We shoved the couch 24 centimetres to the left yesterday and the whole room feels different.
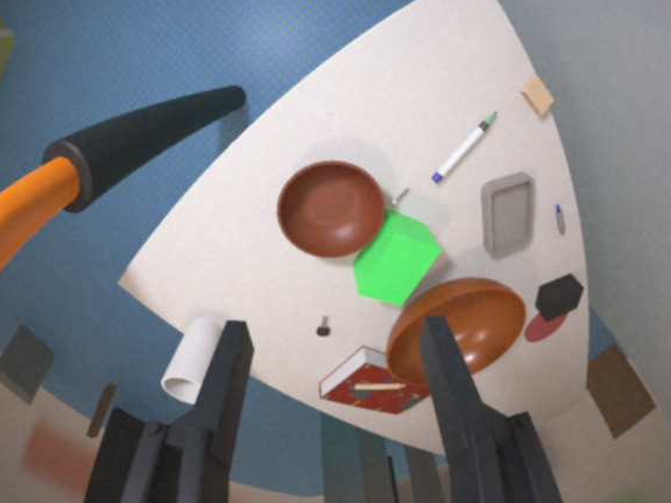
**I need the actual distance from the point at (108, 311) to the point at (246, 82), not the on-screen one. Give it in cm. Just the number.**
153.6

